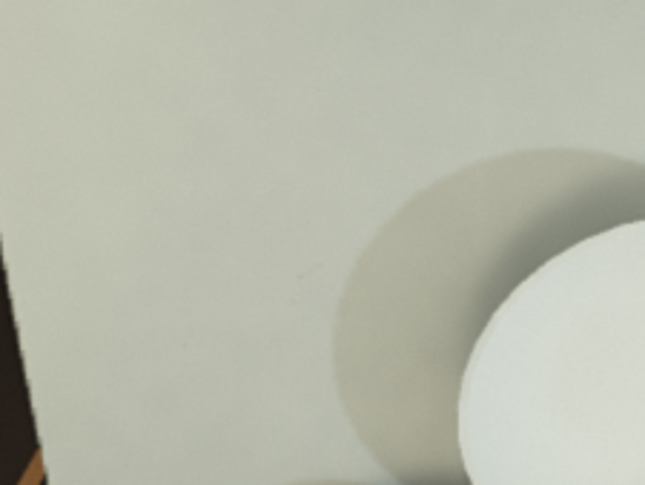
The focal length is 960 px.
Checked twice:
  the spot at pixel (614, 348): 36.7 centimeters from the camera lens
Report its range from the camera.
36.7 centimeters.

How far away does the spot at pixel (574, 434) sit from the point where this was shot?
38 centimeters.

